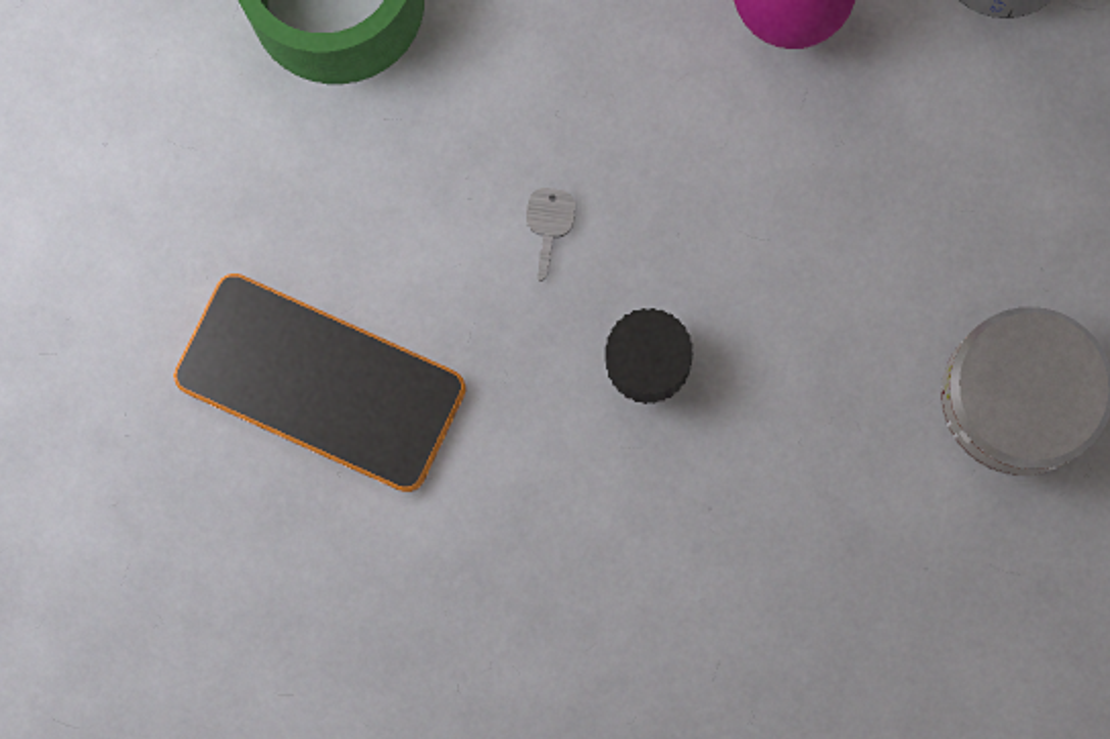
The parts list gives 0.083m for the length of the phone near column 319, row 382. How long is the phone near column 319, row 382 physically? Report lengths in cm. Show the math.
Actual size = 8.3 cm (given)
There's nothing to calculate: the length is 8.3 cm.
